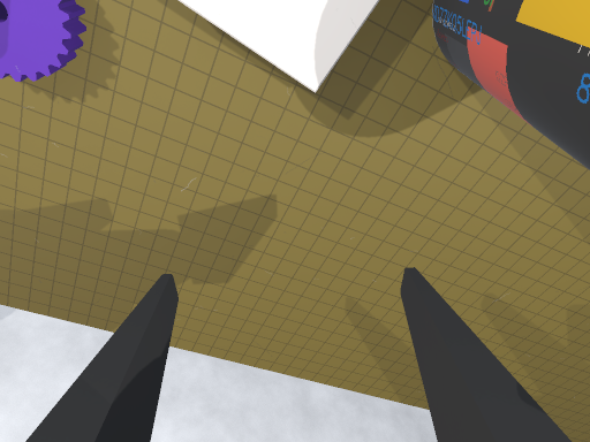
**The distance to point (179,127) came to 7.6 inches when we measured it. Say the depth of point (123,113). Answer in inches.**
It's 7.4 inches away.

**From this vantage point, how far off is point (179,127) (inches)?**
The depth is 7.6 inches.

